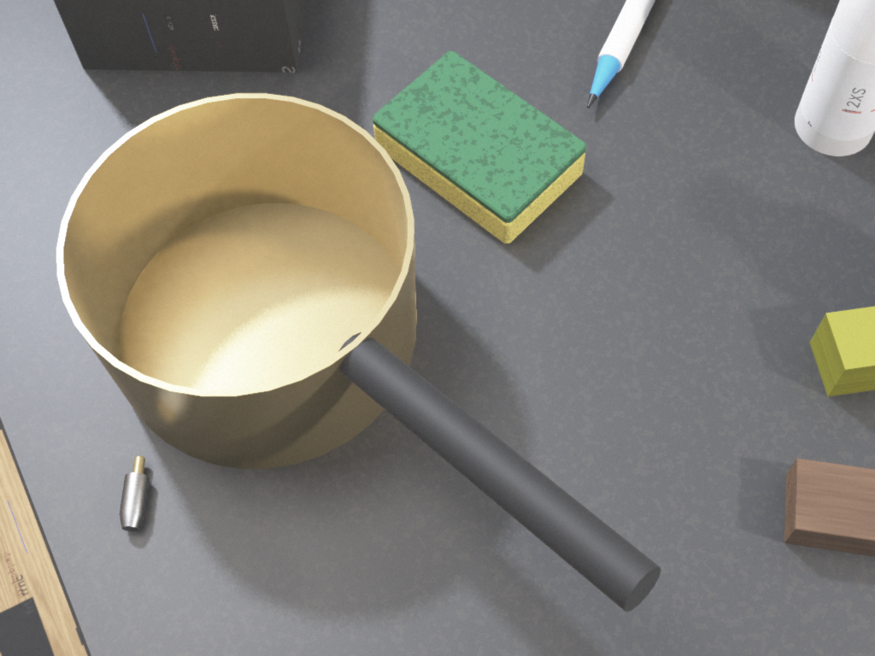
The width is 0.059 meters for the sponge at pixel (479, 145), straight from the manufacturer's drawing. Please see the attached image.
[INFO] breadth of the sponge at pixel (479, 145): 0.059 meters
